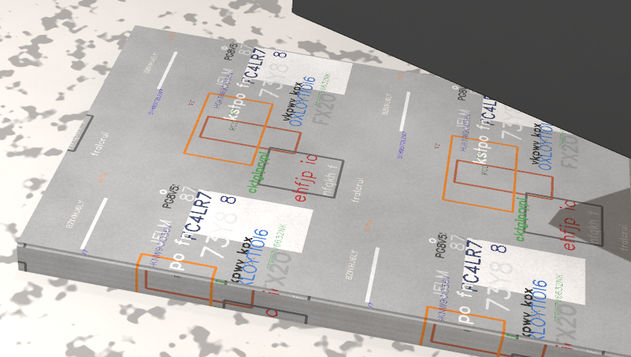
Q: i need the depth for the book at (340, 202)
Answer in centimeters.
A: 44.1
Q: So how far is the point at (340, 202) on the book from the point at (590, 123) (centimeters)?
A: 16
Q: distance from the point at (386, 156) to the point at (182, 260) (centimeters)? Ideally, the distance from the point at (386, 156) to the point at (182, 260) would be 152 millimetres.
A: 9.4
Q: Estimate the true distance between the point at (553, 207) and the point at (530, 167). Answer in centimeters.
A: 2.3
